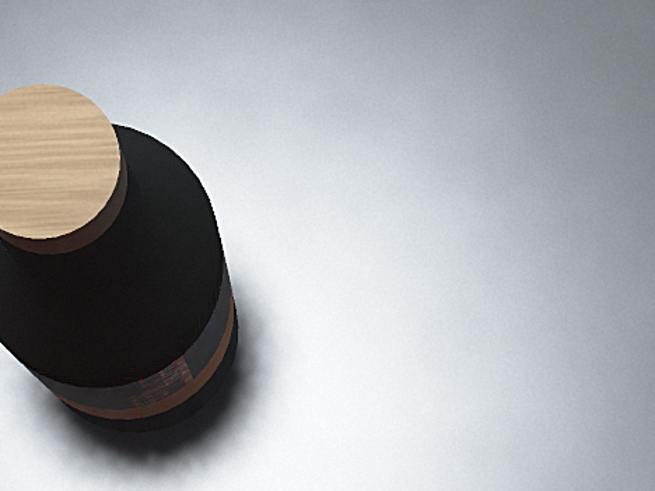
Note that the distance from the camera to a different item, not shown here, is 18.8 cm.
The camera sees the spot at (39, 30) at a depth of 65.1 cm.
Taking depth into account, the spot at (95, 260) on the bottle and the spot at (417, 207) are 21.6 cm apart.
